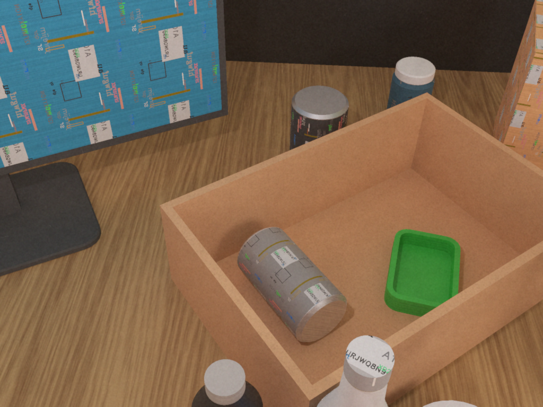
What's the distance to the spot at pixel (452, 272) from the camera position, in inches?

27.5 in

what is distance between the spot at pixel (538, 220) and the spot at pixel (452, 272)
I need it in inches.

4.5 in

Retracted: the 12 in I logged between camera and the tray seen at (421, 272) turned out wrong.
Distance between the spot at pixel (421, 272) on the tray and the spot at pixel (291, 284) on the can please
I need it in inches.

7.1 in

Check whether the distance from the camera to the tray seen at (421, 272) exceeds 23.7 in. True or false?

True

